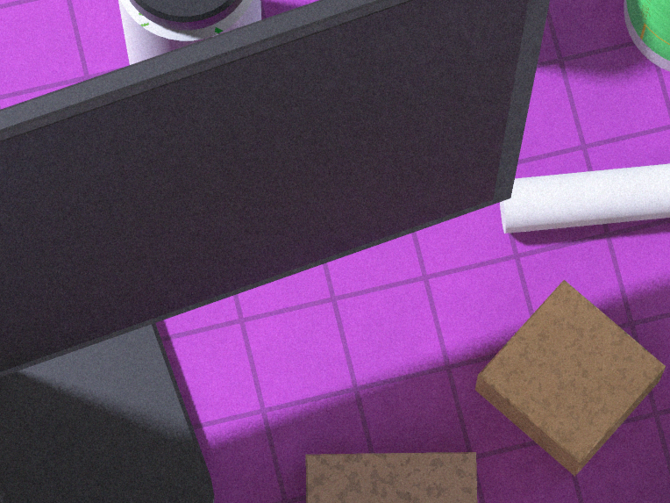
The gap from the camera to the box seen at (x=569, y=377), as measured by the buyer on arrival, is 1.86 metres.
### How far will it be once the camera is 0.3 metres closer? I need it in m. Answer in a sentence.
Going by the figure you gave, it's 1.56 metres.

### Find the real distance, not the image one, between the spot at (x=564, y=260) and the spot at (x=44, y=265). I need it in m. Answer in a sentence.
The distance from the spot at (x=564, y=260) to the spot at (x=44, y=265) is 0.4 metres.

